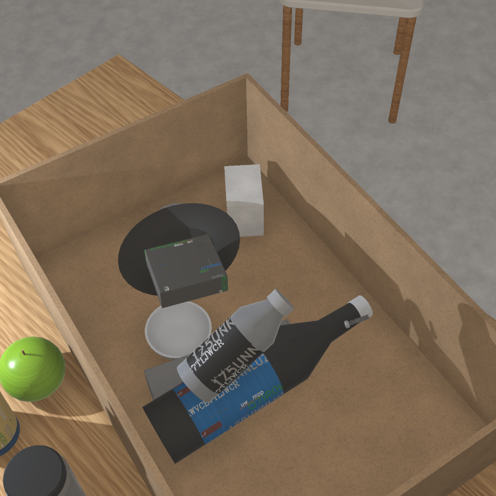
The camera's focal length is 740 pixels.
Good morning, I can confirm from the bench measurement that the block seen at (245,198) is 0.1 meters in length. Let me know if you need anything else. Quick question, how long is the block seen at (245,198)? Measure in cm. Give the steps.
True size ≈ 10.0 cm (your figure)
Answer: 10.0 cm
